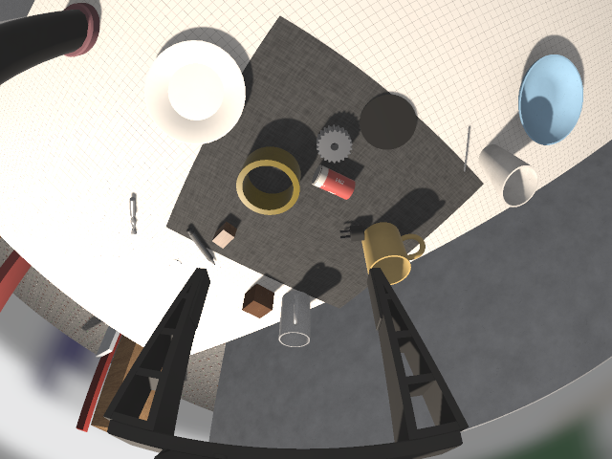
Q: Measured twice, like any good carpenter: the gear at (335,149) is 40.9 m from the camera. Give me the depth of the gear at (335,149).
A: That 40.9 m doesn't fit this picture. I'd estimate 40.9 cm.
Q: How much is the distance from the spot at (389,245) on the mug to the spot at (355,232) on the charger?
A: 6.6 cm
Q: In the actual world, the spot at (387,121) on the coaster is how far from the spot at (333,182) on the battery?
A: 12.3 cm
